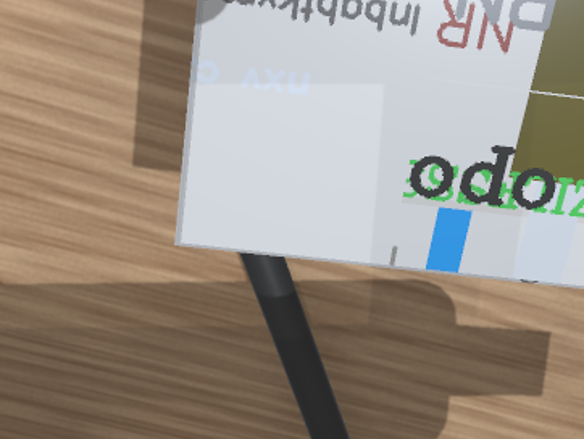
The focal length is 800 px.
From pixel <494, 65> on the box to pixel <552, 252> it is 2.6 cm.
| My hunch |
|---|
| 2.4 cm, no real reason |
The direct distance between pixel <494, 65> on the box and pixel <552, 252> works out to 2.6 cm.
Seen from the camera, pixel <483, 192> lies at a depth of 9.6 cm.
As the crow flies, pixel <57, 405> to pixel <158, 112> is 6.1 cm.
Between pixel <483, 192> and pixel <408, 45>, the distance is 2 cm.
